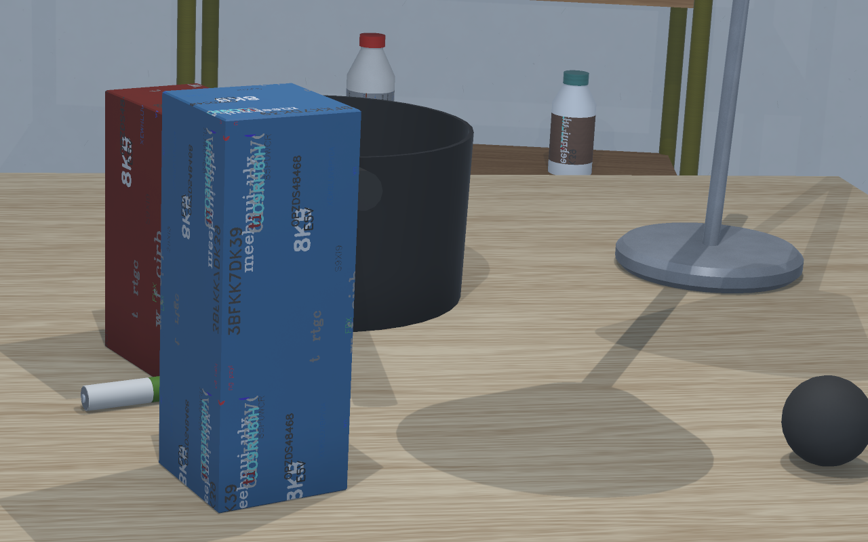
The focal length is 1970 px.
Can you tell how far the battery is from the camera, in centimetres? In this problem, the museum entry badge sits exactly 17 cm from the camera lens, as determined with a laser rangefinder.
109.8
